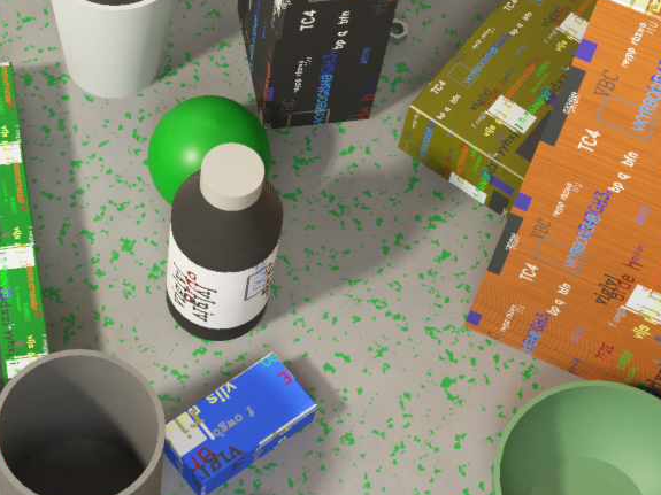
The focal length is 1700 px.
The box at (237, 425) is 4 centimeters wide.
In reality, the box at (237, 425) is 4 centimeters wide.
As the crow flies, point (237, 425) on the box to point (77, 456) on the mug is 8 centimeters.
